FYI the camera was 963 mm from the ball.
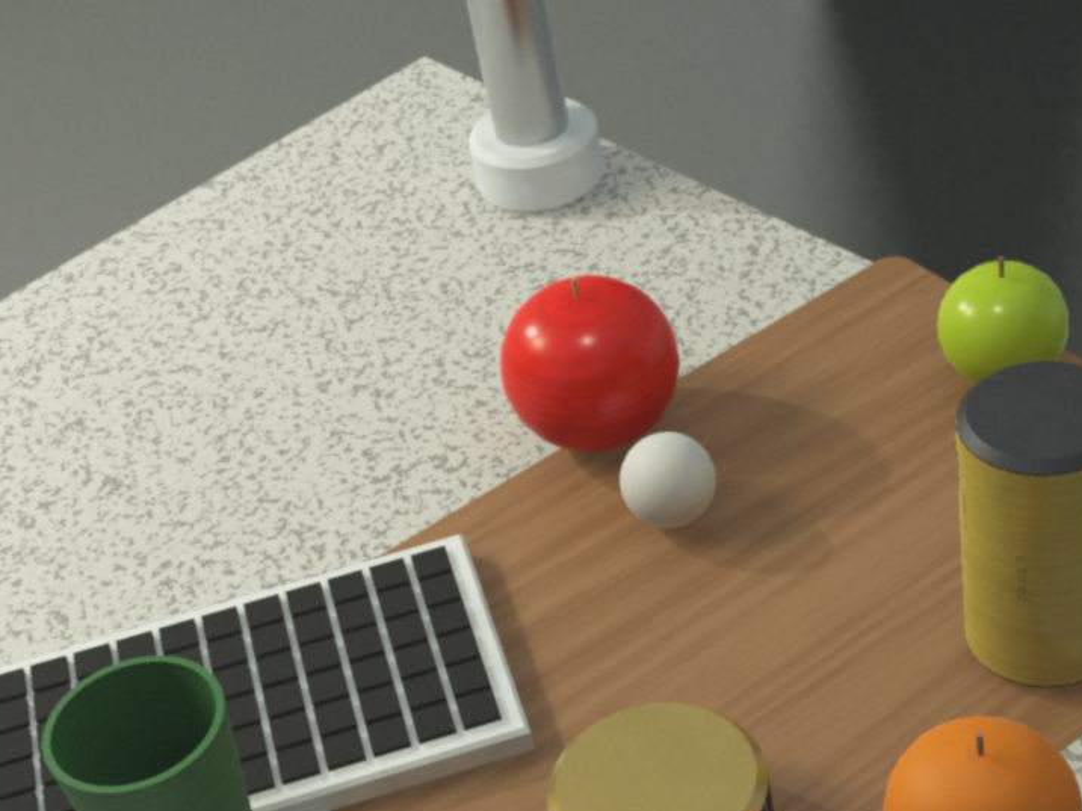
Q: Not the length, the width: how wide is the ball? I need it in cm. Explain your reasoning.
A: Depth = 96.3 cm (your figure)
Edges: (634, 513), (700, 447)
Size in pixels = √((700 - 634)² + (513 - 447)²) = 93 px
Focal length ≈ 2190 px
True size = depth · size in pixels / focal length = 96.3 · 93 / 2190 = 4.1 cm
